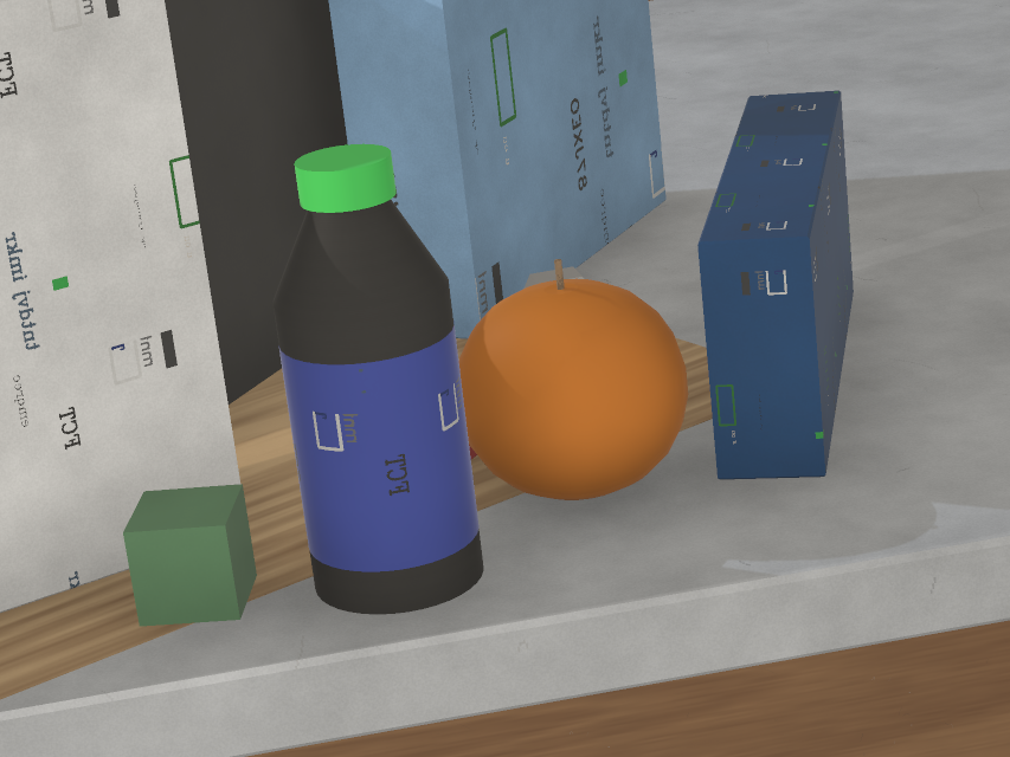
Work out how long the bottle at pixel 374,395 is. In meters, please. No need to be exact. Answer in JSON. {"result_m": 0.15}
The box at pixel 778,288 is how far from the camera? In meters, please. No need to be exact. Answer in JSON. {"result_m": 0.82}
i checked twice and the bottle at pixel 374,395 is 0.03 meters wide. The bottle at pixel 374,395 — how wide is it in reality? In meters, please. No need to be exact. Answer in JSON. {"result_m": 0.03}
